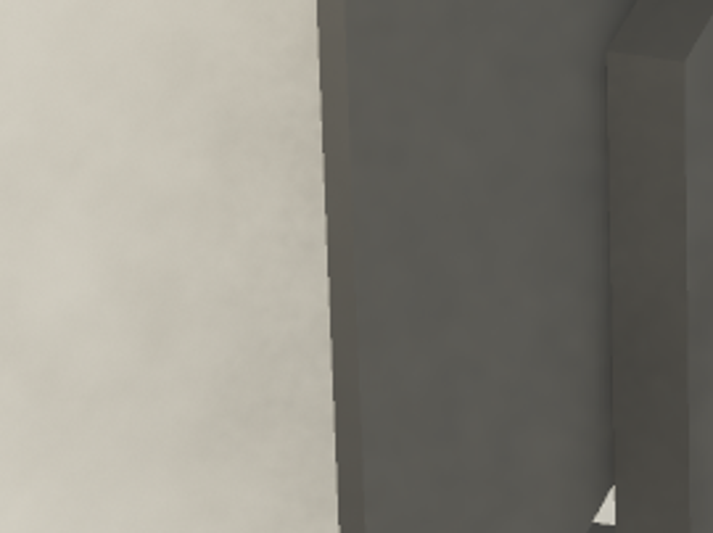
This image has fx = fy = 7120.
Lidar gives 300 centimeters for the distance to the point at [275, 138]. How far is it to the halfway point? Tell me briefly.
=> That comes to 150 centimeters.
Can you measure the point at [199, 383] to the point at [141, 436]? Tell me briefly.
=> I get 3 centimeters.
